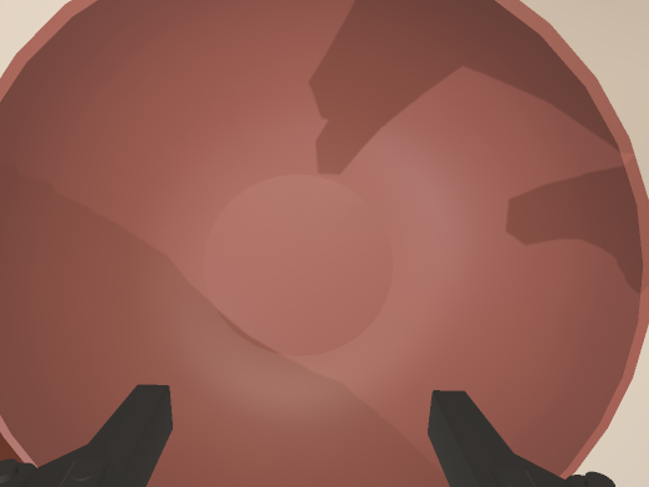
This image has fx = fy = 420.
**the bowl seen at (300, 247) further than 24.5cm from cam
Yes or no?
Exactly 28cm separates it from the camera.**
Yes.

